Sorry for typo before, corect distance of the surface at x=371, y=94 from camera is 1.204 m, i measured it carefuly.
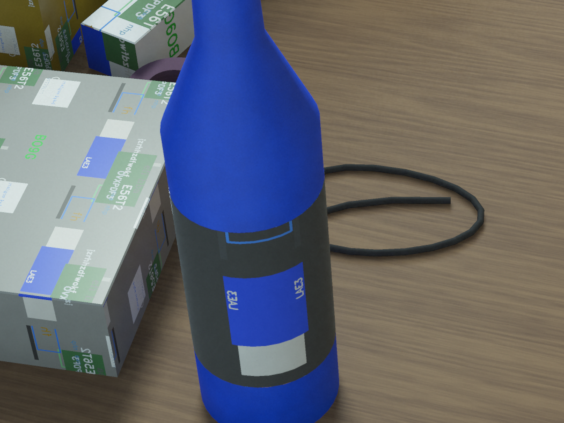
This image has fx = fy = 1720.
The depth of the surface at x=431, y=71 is 1.219 m.
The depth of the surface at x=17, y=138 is 1.098 m.
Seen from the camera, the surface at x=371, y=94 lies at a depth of 1.204 m.
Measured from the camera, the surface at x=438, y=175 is 1.137 m away.
